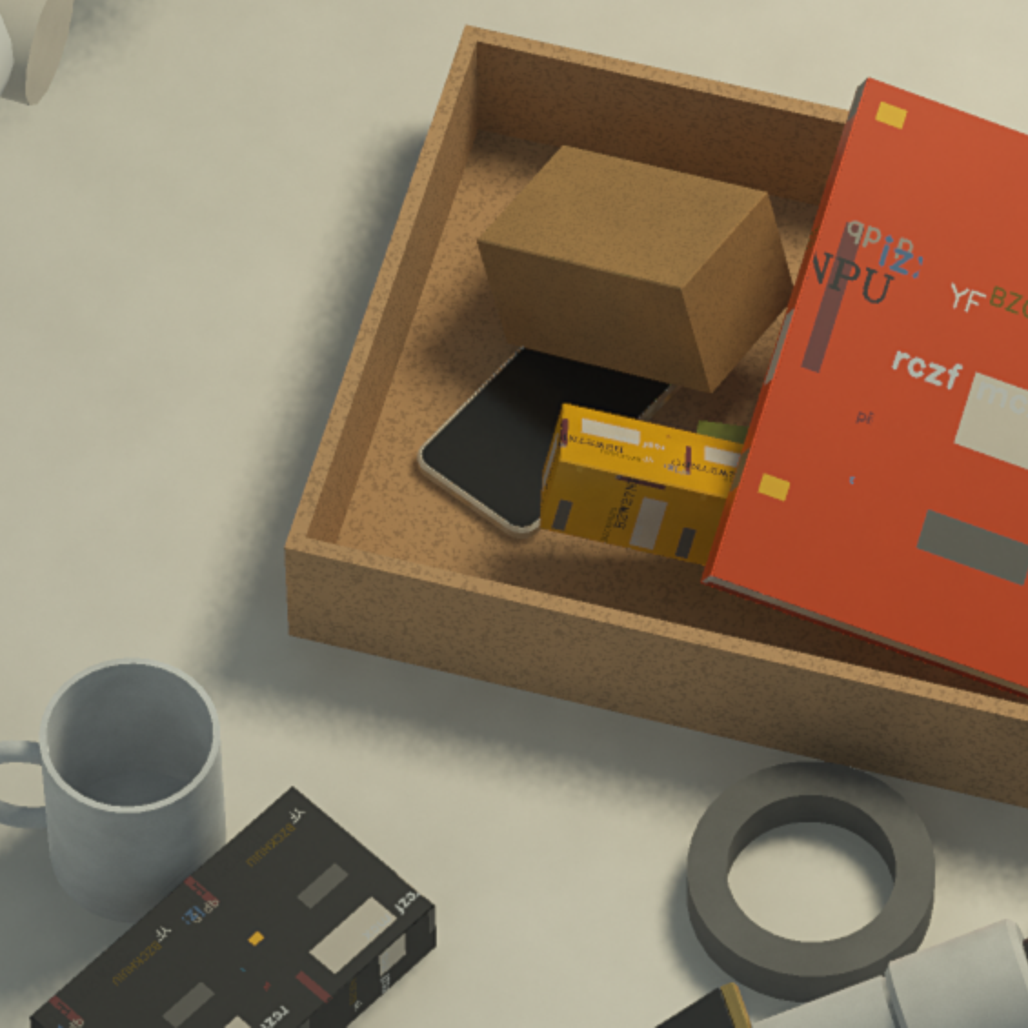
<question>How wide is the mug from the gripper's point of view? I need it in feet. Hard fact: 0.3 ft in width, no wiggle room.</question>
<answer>0.3</answer>
